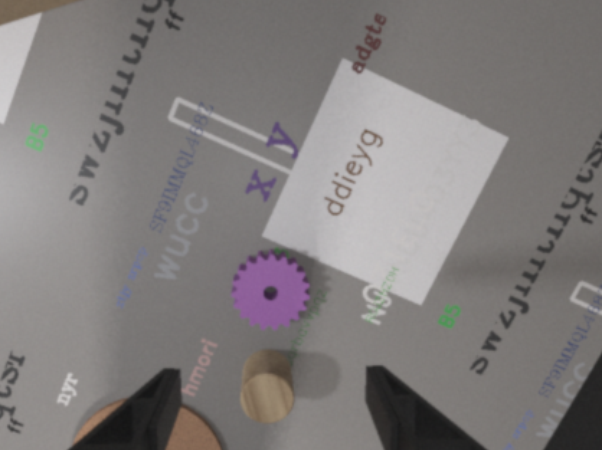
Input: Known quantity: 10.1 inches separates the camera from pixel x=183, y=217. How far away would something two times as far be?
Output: Going by the figure you gave, it's 20.2 inches.
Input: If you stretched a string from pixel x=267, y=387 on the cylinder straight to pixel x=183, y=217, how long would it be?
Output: I get 4.1 inches.
